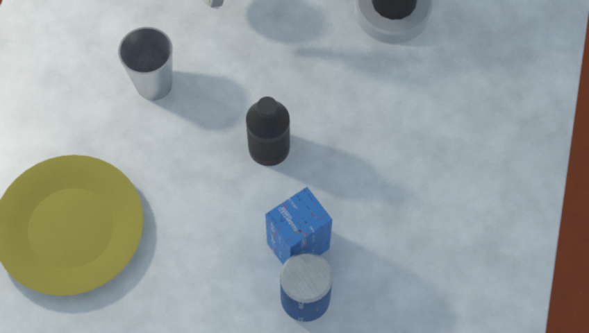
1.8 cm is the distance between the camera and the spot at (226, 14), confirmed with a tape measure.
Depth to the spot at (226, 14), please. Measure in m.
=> I think there's been a mix-up: it looks like 1.77 m, not 1.8 cm.
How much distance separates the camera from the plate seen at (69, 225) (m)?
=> Roughly 1.61 m.
